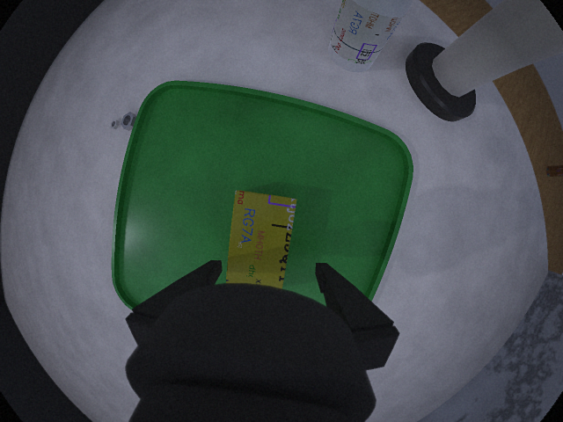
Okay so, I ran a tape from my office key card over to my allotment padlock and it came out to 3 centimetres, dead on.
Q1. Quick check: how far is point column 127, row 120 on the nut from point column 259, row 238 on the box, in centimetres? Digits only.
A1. 18.4

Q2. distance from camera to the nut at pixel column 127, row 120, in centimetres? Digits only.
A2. 15.9

